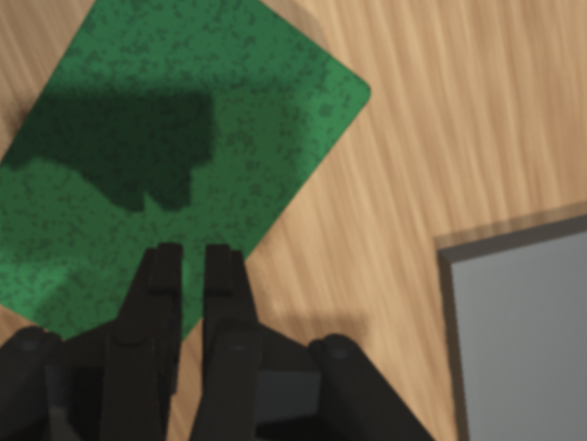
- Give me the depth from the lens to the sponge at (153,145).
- The distance from the camera to the sponge at (153,145) is 15.7 cm.
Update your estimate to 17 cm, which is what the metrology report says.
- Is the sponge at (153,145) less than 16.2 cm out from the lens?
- No.
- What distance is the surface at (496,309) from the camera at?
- The surface at (496,309) sits 25.1 cm from the camera.
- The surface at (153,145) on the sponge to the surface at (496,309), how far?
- From the surface at (153,145) on the sponge to the surface at (496,309) it is 15.5 cm.
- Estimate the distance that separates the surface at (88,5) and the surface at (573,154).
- The vector from the surface at (88,5) to the surface at (573,154) has a length of 18 cm.
